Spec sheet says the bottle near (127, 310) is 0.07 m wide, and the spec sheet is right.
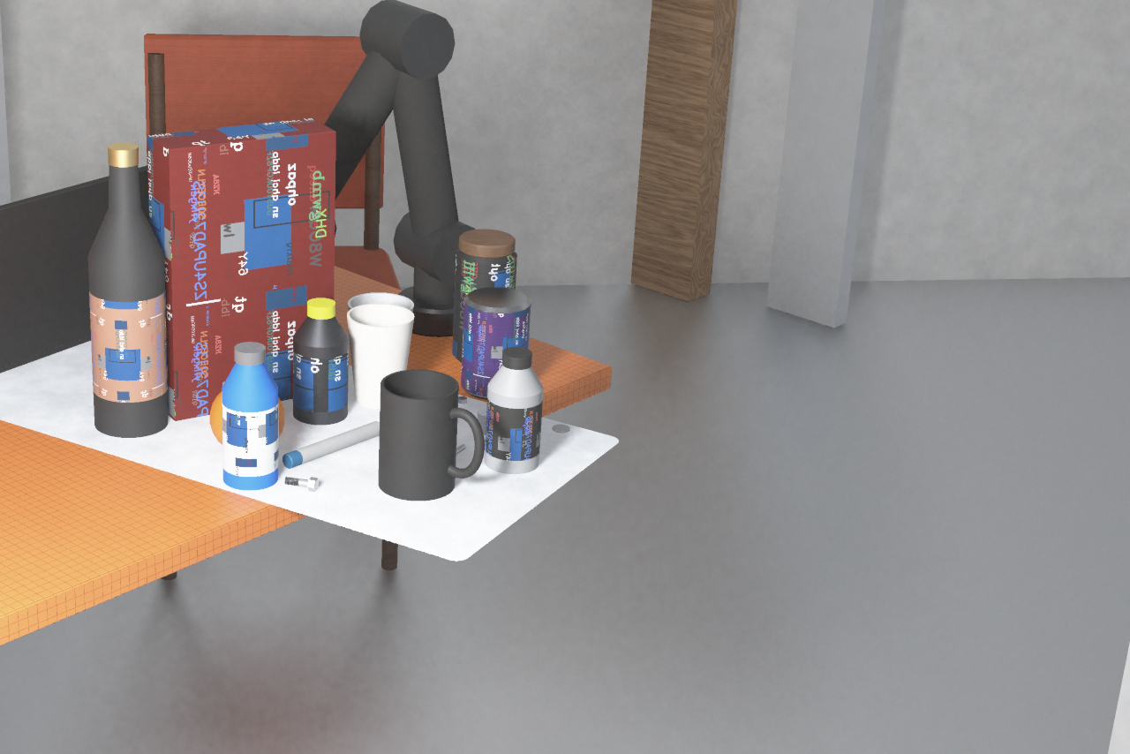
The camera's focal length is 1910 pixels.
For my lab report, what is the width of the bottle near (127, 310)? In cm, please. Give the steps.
True span: about 7.0 cm (your figure)
So the width is 7.0 cm.
